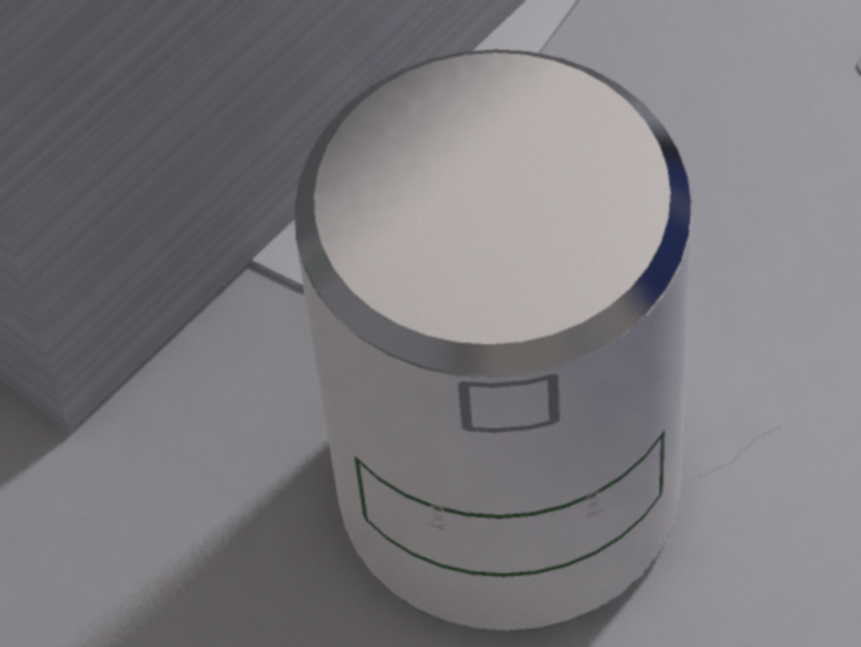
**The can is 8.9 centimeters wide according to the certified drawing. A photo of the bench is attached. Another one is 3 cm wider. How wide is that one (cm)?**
It works out to 11.9 cm.

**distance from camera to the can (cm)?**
65 cm from the camera.

